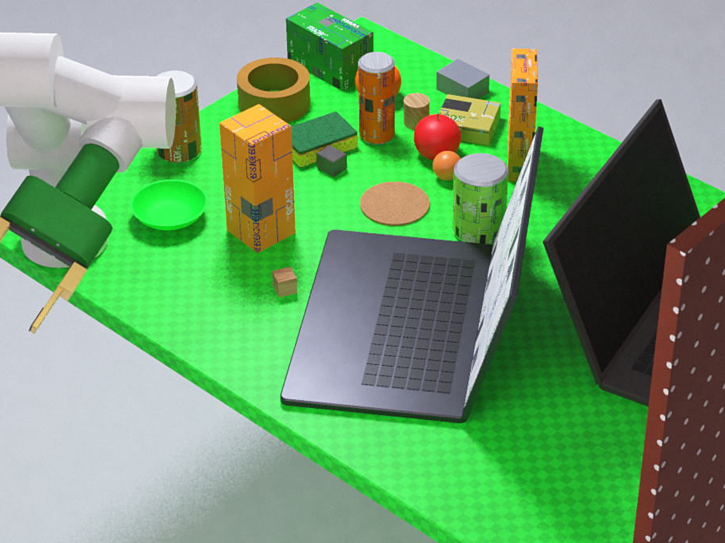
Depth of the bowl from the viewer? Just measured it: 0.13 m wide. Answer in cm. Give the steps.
Real size ~ 13.0 cm (your figure)
Edge pixels: (130, 204), (206, 204)
Apparent size = 206 - 130 = 76 px
Focal length ~ 1880 px
Depth = focal length * real size / apparent size = 1880 * 13.0 / 76 = 321.6 cm
